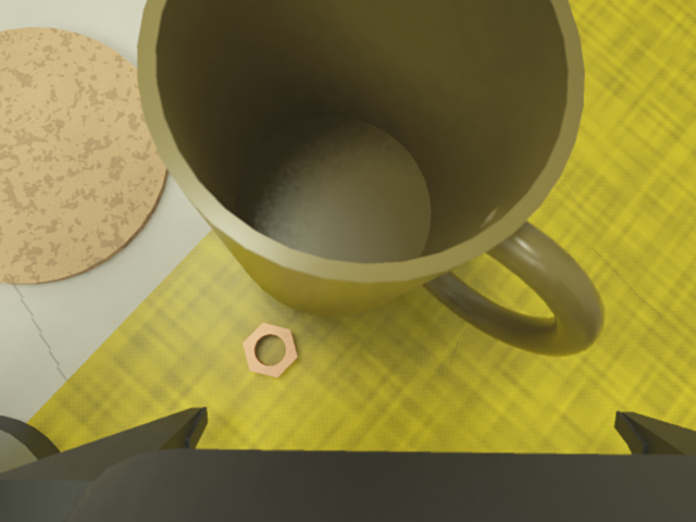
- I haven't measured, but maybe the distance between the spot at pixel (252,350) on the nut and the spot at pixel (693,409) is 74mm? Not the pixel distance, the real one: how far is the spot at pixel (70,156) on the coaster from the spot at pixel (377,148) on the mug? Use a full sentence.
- Measured in 3D, the distance from the spot at pixel (70,156) on the coaster to the spot at pixel (377,148) on the mug is 108mm.
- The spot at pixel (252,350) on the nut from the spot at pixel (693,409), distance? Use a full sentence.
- In the real scene, the spot at pixel (252,350) on the nut and the spot at pixel (693,409) are separated by 159mm, point to point.
